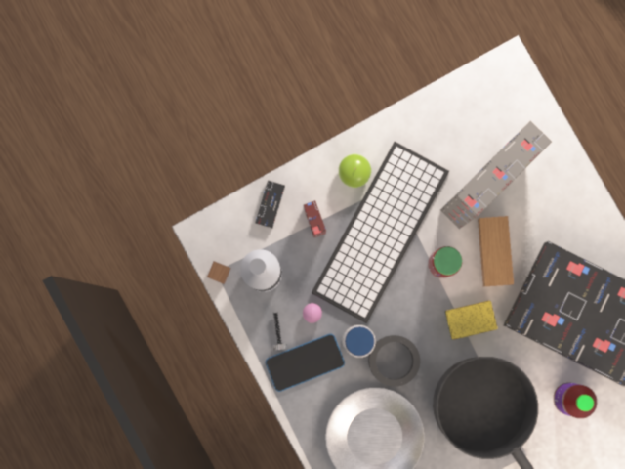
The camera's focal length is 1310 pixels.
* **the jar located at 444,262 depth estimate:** 2.58 m
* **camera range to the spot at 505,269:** 2.66 m
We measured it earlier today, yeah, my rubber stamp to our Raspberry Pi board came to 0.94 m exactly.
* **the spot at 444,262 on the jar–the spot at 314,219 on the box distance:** 0.27 m
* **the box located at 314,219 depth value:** 2.62 m
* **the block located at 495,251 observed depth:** 2.67 m
